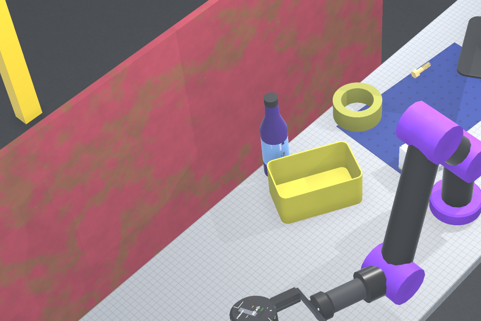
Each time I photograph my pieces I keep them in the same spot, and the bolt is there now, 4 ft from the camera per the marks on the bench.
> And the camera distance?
4 ft
